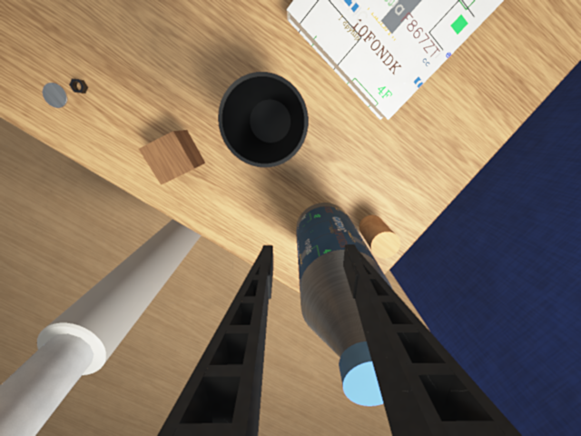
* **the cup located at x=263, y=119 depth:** 292 millimetres
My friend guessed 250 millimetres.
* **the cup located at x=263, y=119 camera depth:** 292 millimetres
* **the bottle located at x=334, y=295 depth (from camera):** 175 millimetres
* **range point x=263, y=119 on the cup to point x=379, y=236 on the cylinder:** 171 millimetres
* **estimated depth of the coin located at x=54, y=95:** 285 millimetres
